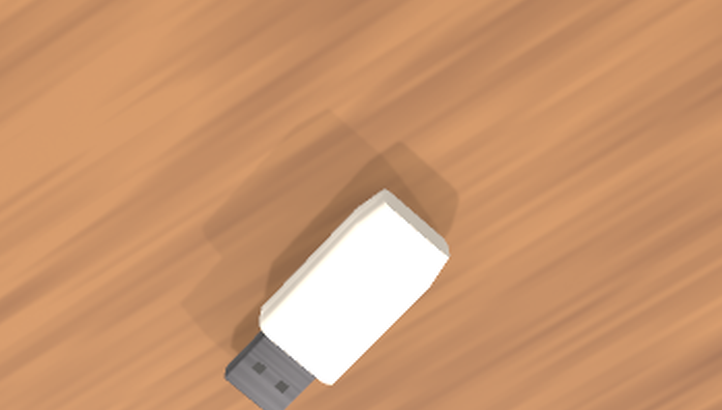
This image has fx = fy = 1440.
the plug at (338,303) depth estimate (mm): 244
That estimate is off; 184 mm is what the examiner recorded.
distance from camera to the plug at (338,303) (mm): 184
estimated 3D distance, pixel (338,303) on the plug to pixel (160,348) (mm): 27
